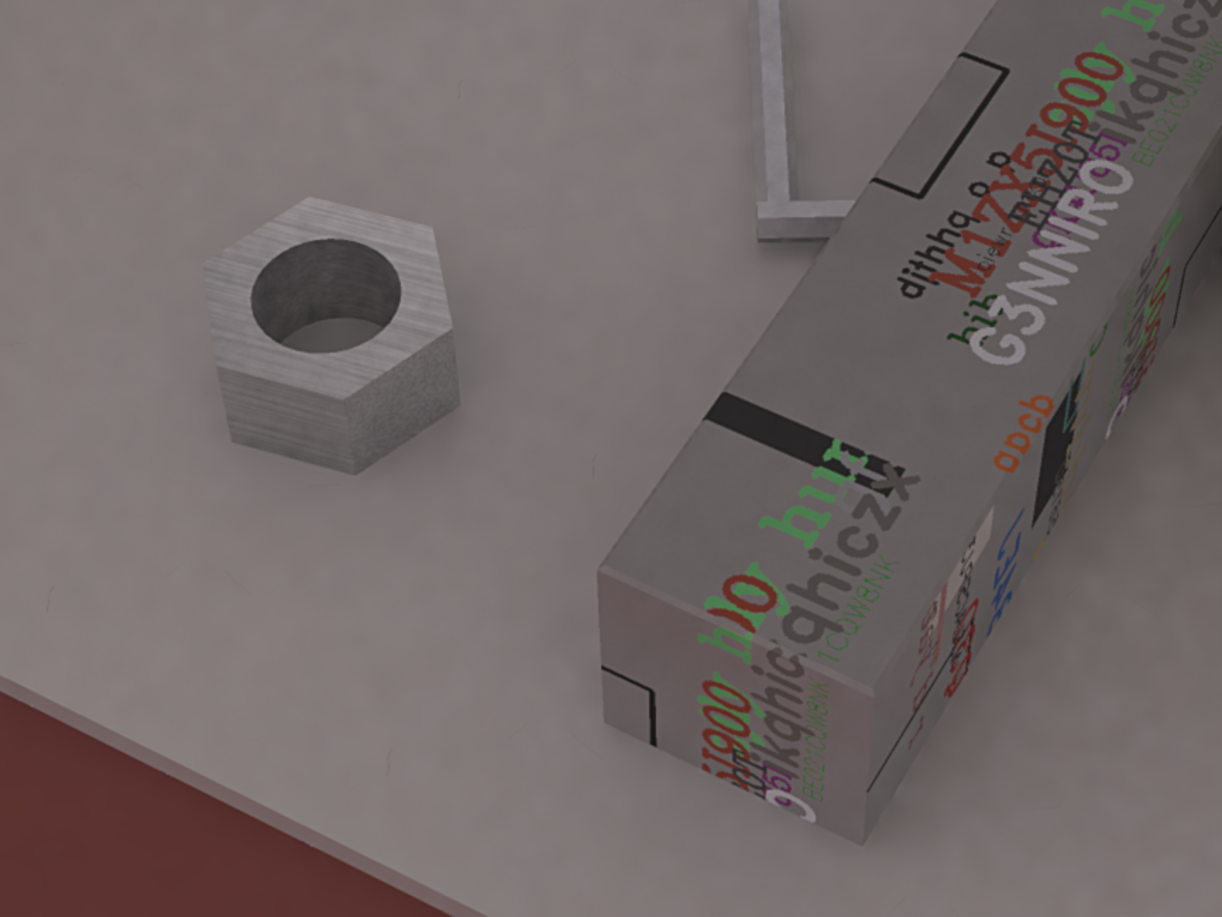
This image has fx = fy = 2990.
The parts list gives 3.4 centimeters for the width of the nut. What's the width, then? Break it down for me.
True size = 3.4 cm (given)
There's nothing to calculate: the width is 3.4 cm.
